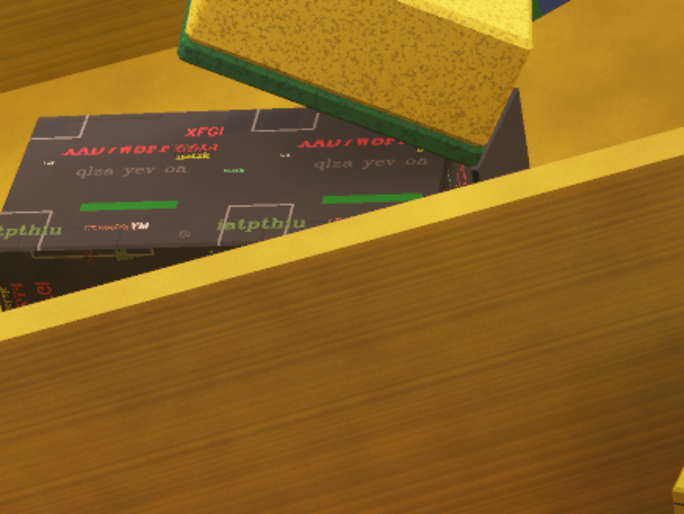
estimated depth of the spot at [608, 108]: 96 centimetres
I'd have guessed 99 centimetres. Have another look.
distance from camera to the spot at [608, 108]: 96 centimetres
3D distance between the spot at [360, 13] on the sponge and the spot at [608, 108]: 19 centimetres
